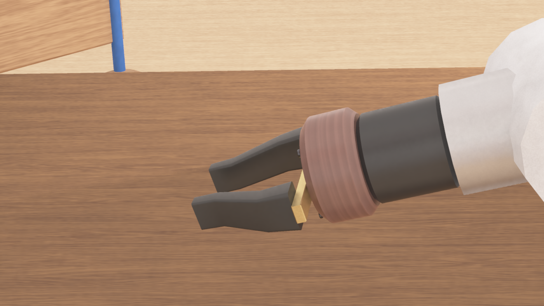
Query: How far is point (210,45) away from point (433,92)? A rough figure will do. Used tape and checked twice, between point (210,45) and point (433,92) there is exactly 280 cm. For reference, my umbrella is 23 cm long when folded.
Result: 280 cm
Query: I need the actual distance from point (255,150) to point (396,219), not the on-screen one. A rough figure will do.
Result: 37 cm
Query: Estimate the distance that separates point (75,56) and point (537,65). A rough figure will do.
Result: 357 cm
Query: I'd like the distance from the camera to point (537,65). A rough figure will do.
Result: 47 cm
